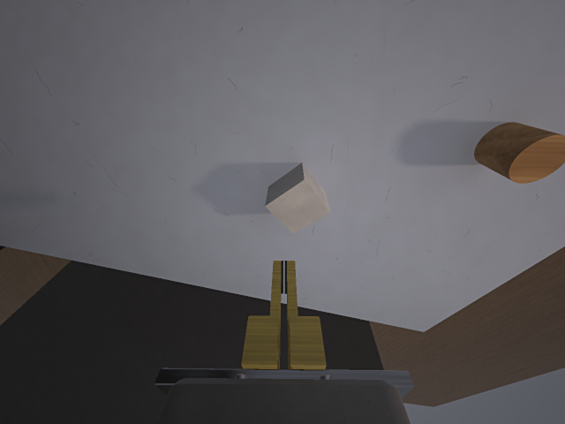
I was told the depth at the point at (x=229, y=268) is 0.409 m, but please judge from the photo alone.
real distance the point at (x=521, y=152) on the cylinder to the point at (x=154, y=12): 0.297 m
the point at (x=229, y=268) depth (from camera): 0.319 m
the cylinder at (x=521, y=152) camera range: 0.161 m
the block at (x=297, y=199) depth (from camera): 0.195 m
